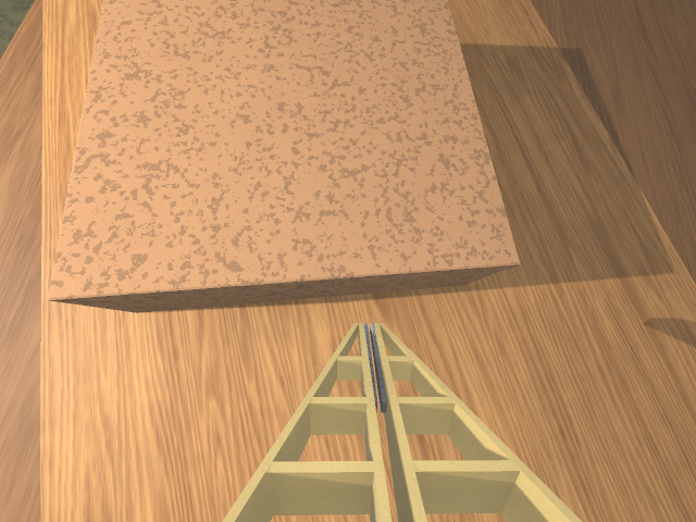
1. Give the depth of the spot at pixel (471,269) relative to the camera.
133 mm
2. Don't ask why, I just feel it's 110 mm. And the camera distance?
133 mm
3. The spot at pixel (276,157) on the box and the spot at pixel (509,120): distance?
214 mm
